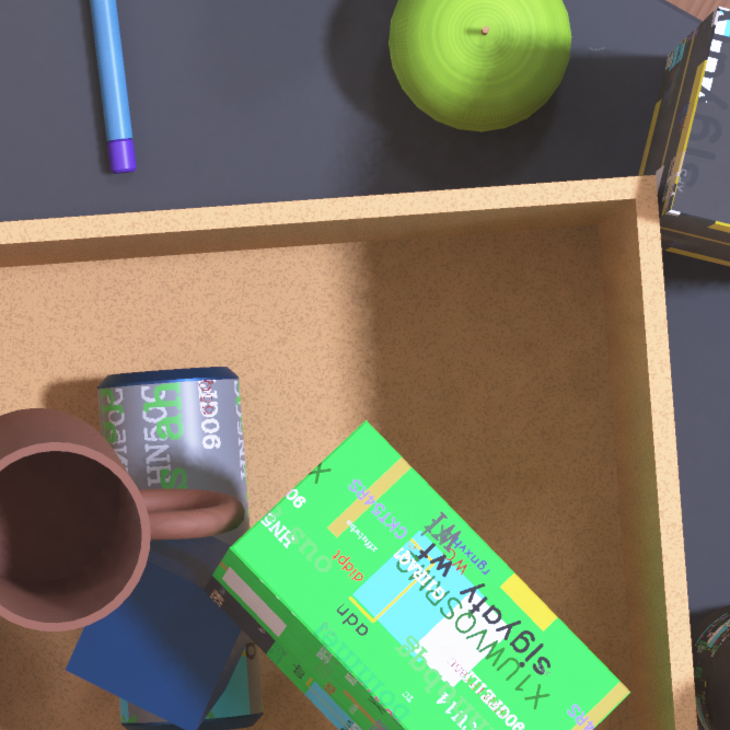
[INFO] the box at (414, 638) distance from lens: 1.65 m.
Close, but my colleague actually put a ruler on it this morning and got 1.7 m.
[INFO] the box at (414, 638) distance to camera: 1.7 m.
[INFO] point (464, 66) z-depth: 1.83 m.
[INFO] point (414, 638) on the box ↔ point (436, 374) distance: 0.21 m.
